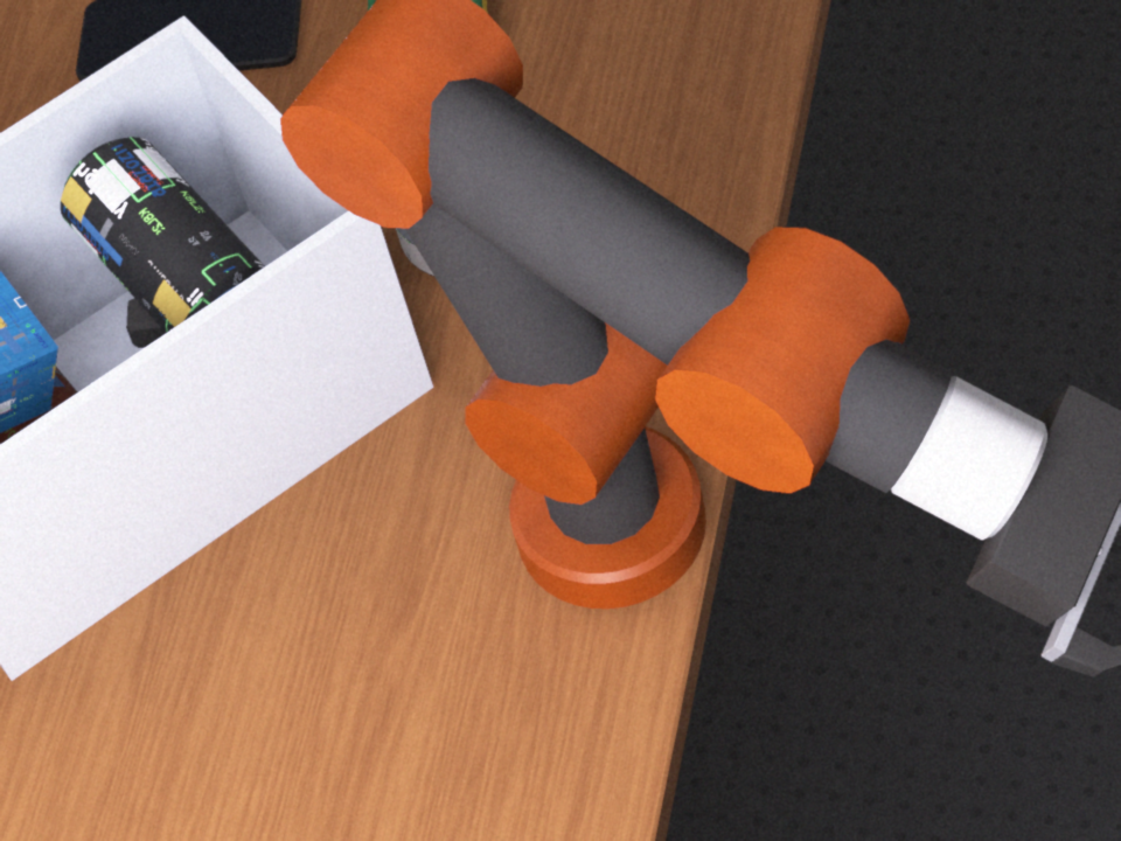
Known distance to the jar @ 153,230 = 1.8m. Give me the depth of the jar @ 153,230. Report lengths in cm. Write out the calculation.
Distance from the camera = 180.0 cm (your figure)
Answer: 180.0 cm
